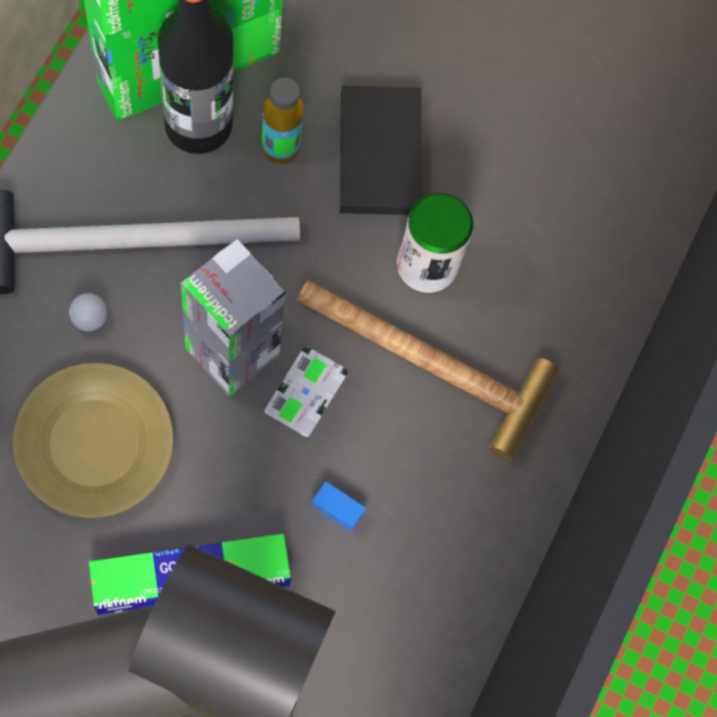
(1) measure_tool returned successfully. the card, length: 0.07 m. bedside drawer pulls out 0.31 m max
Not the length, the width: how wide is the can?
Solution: 0.05 m
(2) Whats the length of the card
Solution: 0.07 m
